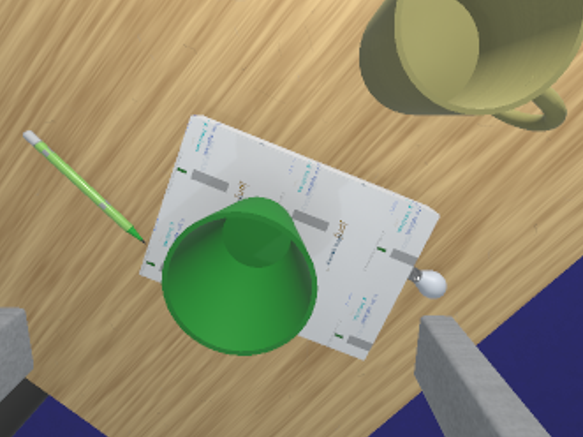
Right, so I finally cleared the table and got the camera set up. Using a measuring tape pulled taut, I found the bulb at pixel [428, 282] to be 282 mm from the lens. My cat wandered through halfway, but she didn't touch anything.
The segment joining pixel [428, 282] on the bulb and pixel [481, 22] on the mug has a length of 200 mm.
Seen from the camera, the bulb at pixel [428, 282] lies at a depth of 282 mm.
